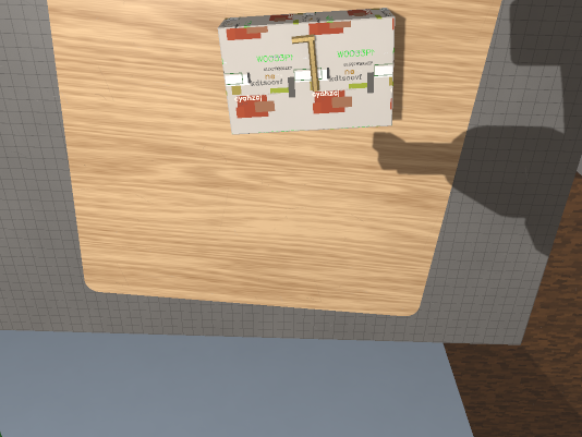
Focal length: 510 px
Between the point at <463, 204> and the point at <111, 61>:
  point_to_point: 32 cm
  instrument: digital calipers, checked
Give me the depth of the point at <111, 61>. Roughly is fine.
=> 39 cm.
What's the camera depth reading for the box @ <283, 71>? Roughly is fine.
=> 35 cm.
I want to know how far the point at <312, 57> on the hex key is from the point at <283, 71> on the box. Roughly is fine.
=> 2 cm.
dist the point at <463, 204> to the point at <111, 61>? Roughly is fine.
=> 32 cm.
